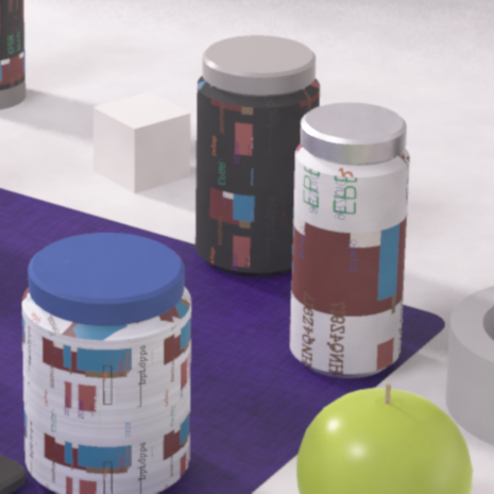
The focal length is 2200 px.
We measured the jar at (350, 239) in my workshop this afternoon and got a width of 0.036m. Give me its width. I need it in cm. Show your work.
Actual span ≈ 3.6 cm (as stated)
Answer: 3.6 cm
